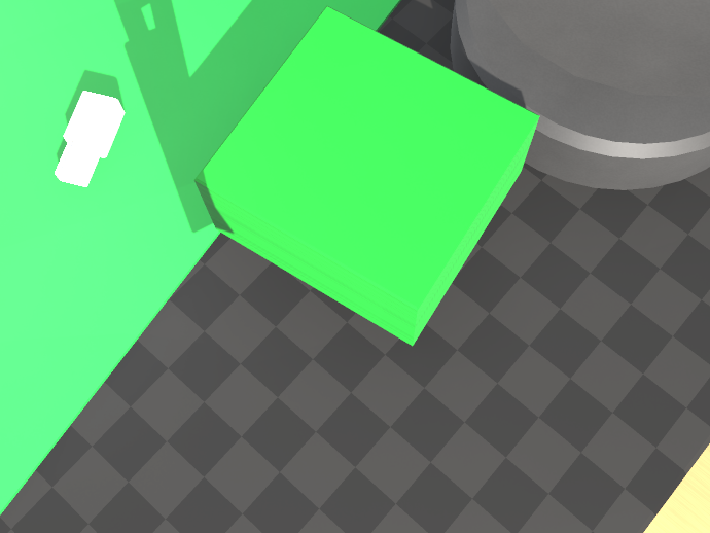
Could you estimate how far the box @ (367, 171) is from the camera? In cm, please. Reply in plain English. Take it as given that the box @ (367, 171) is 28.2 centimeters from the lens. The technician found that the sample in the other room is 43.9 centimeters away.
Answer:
The depth is 28.2 centimeters.
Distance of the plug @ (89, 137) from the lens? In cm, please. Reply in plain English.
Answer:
It's 32.4 centimeters away.
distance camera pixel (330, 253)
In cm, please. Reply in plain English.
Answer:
27.3 centimeters from the camera.
